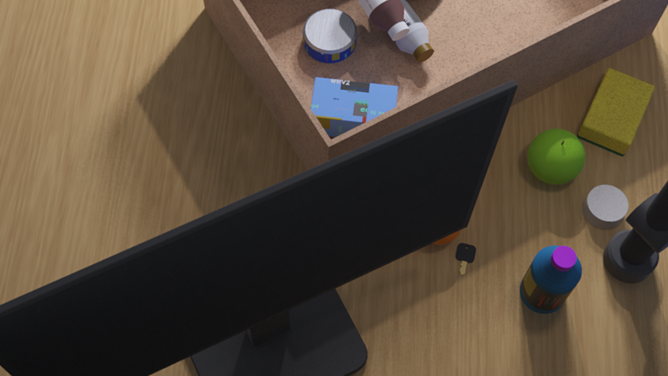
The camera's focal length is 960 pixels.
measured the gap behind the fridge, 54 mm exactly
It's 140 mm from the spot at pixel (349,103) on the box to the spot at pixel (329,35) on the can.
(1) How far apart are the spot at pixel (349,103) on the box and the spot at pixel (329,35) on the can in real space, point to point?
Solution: 140 mm.
